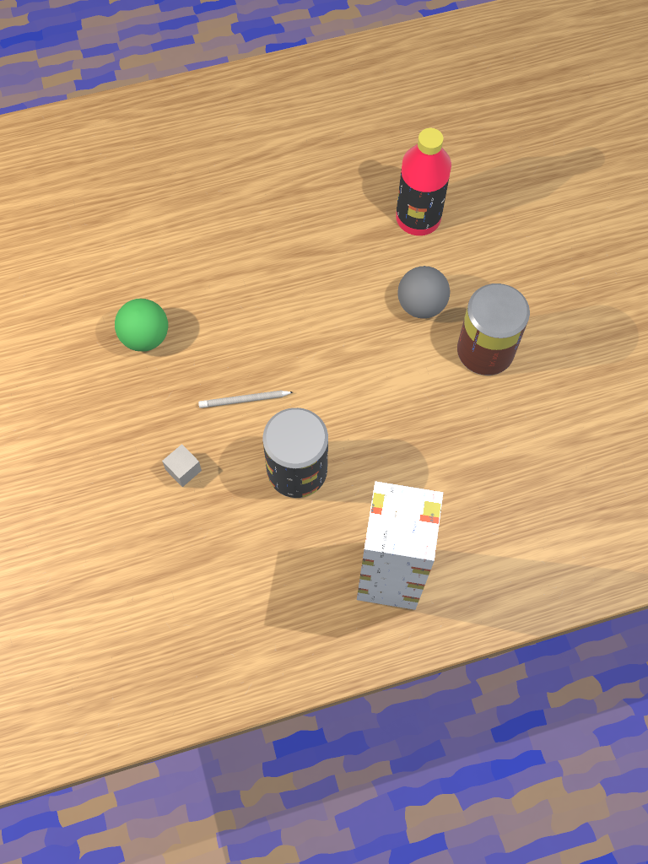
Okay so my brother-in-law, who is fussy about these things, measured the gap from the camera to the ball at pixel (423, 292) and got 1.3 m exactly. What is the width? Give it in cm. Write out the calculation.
Depth = 130.0 cm (as stated)
Endpoints: (405, 310), (442, 273)
Size in pixels = sqrt((442 - 405)^2 + (310 - 273)^2) = 52 px
Focal length ≈ 1050 px
Physical size = depth * size in pixels / focal length = 130.0 * 52 / 1050 = 6.4 cm
